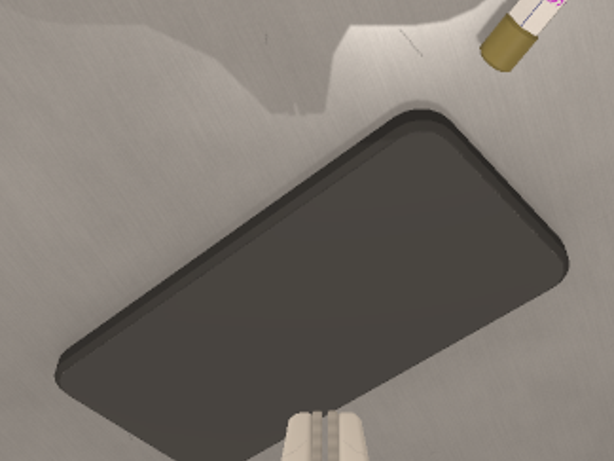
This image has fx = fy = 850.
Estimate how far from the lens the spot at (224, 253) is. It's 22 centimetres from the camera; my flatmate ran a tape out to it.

That's 22 centimetres.

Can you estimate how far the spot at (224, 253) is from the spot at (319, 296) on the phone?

Straight line: 2.8 centimetres.

